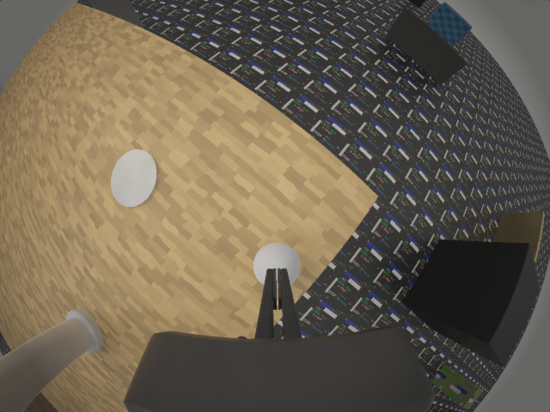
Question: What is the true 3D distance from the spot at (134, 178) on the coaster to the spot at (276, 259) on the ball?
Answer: 23.9 cm

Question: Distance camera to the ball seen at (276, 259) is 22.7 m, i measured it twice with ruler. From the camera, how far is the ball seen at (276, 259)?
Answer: Roughly 22.7 cm. The 22.7 m figure must have the wrong number or unit.

